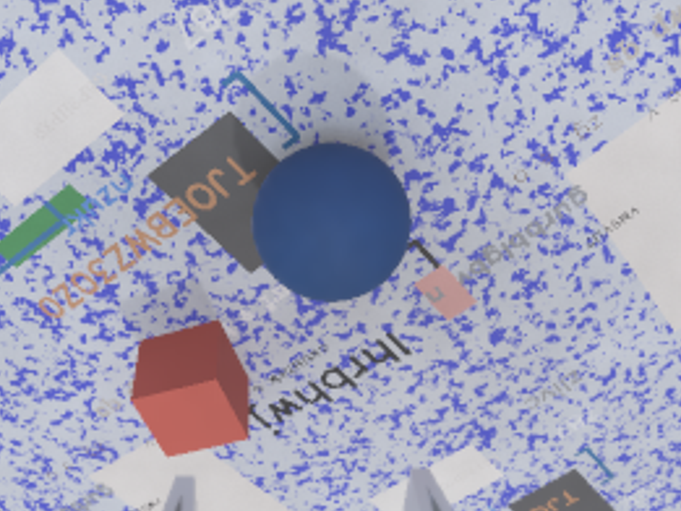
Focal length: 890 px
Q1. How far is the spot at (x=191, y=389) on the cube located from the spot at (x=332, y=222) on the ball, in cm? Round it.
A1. It's about 7 cm.

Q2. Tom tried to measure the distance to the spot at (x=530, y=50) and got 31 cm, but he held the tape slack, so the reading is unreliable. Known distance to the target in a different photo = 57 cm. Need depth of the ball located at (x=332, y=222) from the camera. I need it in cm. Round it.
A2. Approximately 20 cm.

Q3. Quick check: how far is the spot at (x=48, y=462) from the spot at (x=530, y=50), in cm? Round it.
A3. I'd say 21 cm.

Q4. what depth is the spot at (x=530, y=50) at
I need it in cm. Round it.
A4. It's 22 cm away.

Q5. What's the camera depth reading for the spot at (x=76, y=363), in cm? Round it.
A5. The depth is 27 cm.

